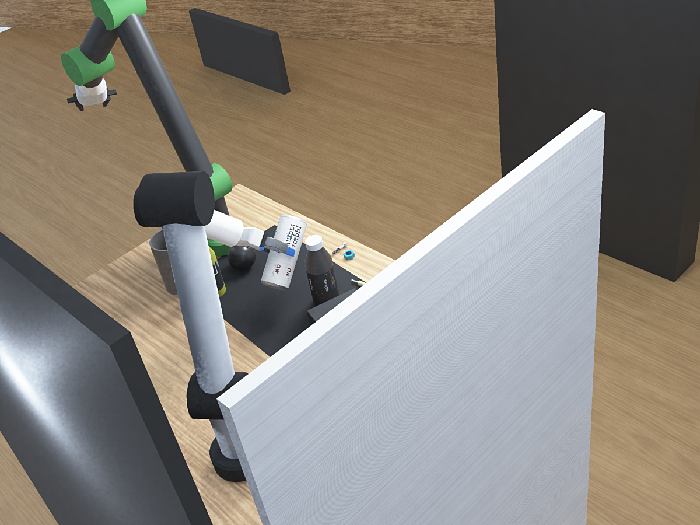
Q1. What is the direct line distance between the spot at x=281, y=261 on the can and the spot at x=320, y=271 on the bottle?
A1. 0.08 m

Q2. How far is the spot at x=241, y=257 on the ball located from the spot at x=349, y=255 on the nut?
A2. 0.21 m

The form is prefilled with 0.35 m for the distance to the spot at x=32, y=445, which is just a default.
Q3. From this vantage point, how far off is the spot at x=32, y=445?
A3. 1.46 m

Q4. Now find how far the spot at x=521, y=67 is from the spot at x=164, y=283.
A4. 1.54 m

